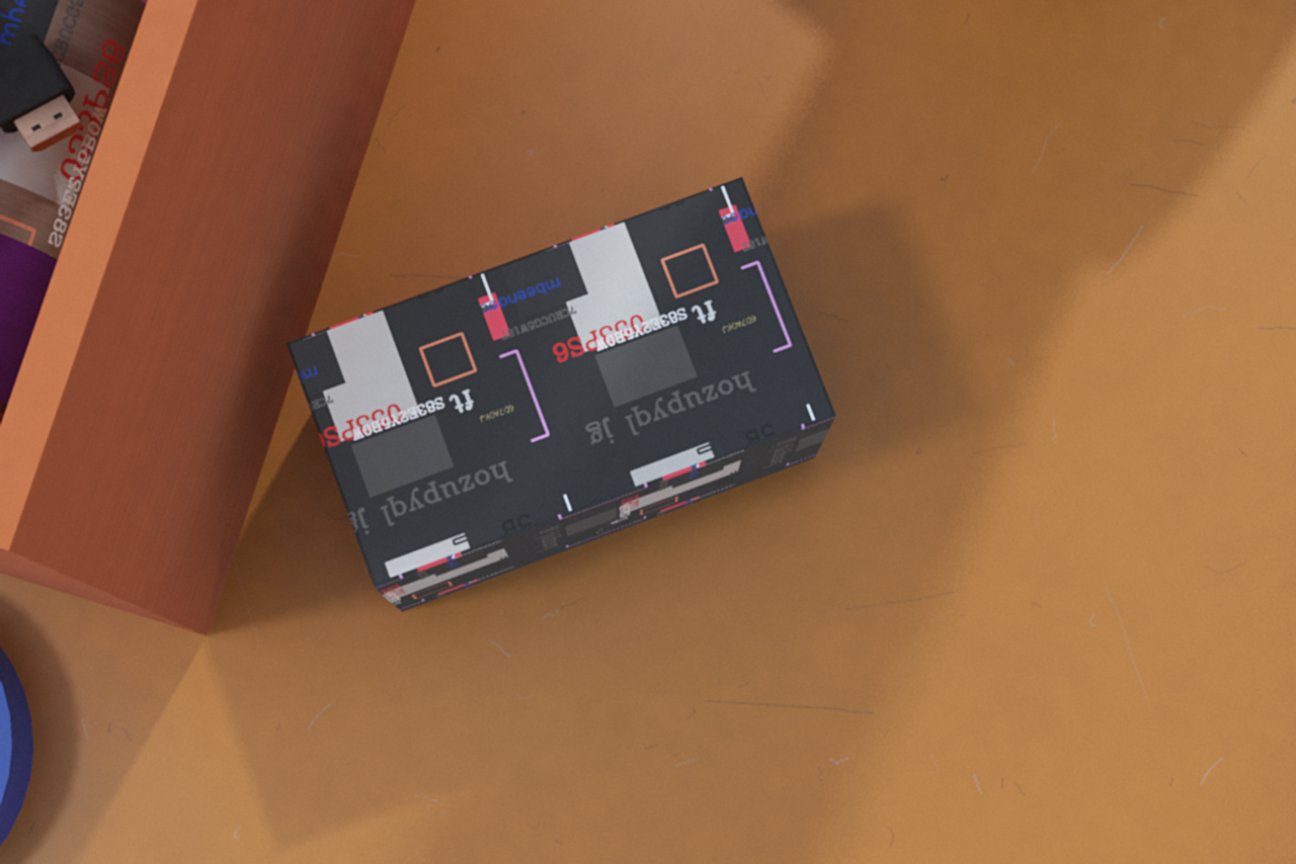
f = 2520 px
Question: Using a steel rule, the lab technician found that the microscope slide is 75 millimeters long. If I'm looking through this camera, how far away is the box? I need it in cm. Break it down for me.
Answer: Real size ≈ 12.1 cm
Edges: (336, 480), (795, 312)
Size in pixels = √((795 − 336)² + (480 − 312)²) = 489 px
Depth = focal length × real size ÷ size in pixels = 2520 × 12.1 ÷ 489 = 62.4 cm
